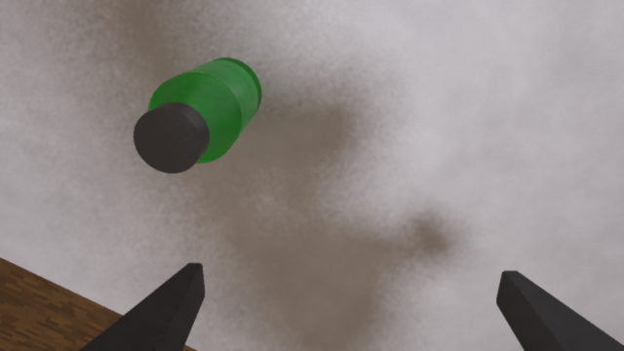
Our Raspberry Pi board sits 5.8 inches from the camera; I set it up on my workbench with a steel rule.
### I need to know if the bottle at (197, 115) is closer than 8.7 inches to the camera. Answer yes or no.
Yes

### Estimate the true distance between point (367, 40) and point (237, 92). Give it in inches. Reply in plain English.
Going straight from point (367, 40) to point (237, 92) covers 3.9 inches.

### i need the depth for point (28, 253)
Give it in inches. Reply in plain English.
The distance between the lens and point (28, 253) is 13.4 inches.

